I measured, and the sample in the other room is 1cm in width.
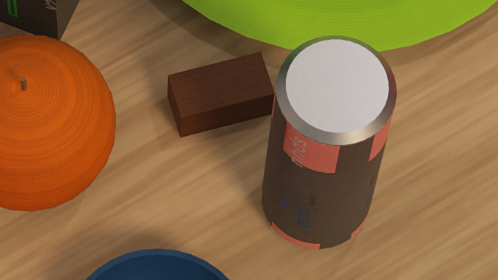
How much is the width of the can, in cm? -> About 5.2cm.
